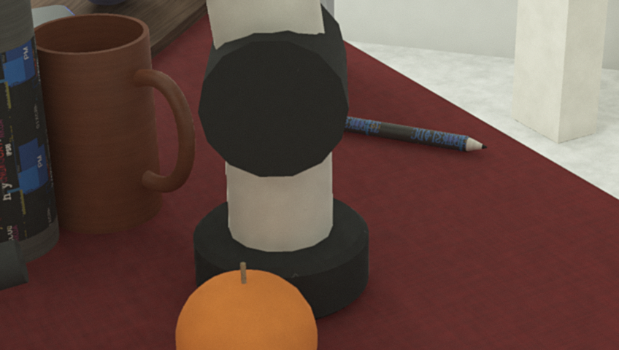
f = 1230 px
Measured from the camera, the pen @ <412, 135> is 84 centimetres away.
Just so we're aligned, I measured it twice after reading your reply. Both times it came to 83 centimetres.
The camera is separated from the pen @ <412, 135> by 83 centimetres.
